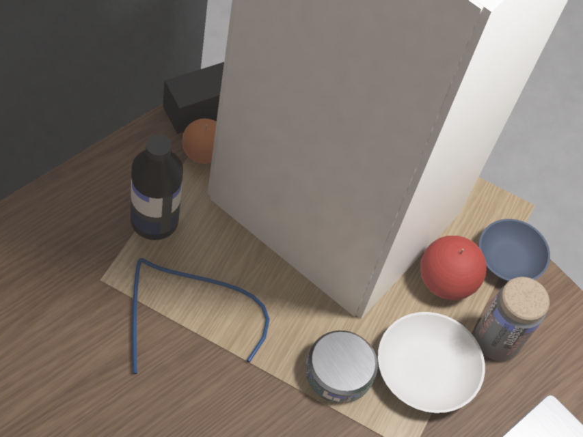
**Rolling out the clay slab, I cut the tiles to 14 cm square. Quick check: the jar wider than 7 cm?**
Nope.

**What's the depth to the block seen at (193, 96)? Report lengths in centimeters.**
154 cm.

